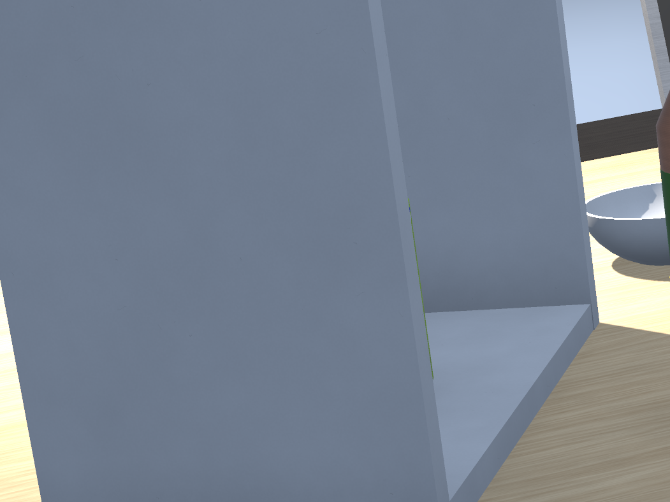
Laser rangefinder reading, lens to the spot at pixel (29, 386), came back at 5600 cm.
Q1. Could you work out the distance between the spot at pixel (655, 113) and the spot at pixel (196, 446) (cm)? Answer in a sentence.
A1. The distance is about 501.1 cm.

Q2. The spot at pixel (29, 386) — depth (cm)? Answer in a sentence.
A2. It looks closer to 69.3 cm, so I'd double-check that 5600 cm.

